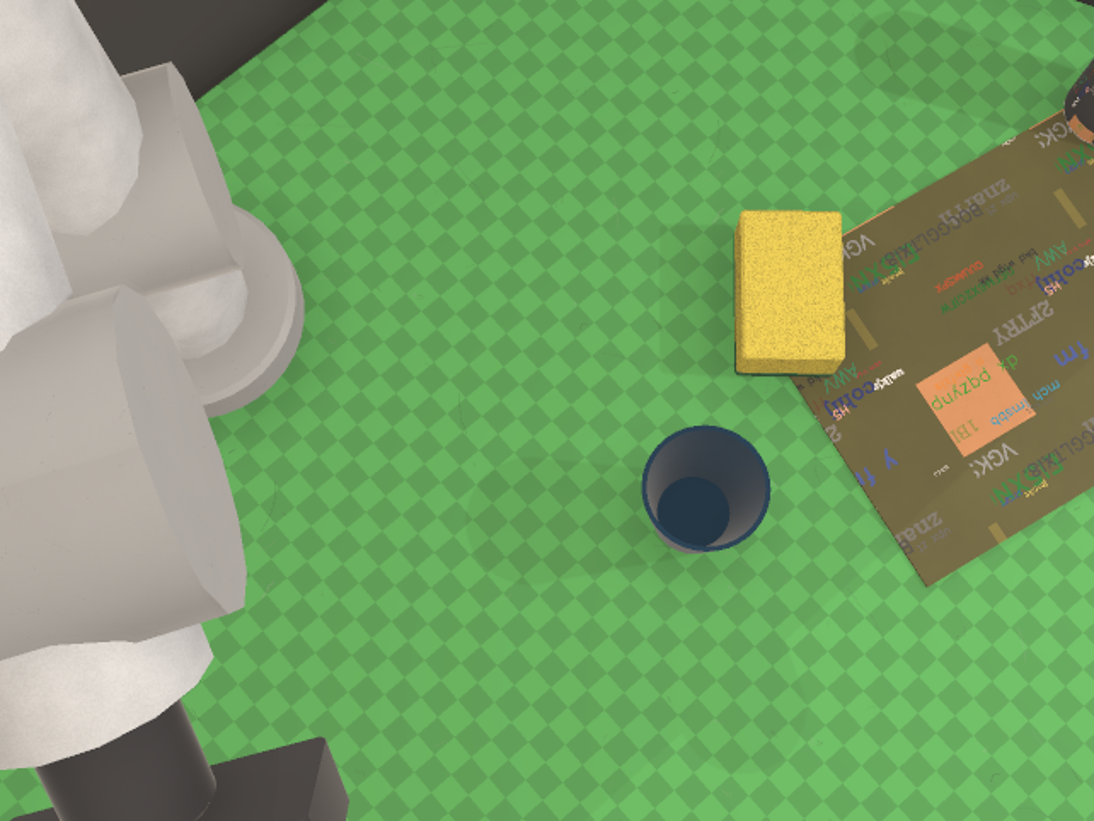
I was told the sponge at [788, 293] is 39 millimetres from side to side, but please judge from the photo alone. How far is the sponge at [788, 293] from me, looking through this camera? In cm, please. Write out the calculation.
Real size ≈ 6.7 cm
Edge pixels: (735, 292), (842, 292)
Size in the image = 842 - 735 = 107 px
Focal length ≈ 1260 px
Depth = focal length * real size / size in the image = 1260 * 6.7 / 107 = 78.9 cm
